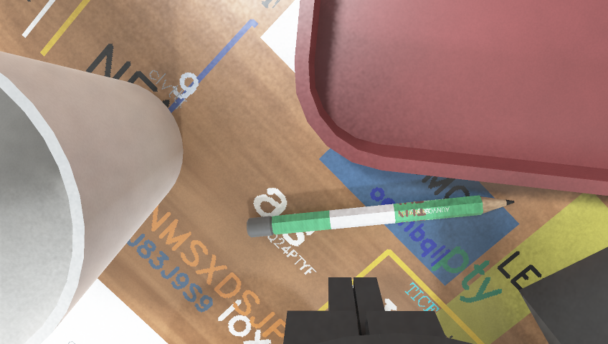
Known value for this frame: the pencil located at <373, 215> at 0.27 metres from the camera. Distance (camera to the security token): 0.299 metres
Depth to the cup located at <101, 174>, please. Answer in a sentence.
That's 0.161 metres.

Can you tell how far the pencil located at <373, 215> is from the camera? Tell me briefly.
According to the information above, 0.27 metres.

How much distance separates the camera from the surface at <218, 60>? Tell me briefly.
Depth: 0.271 metres.

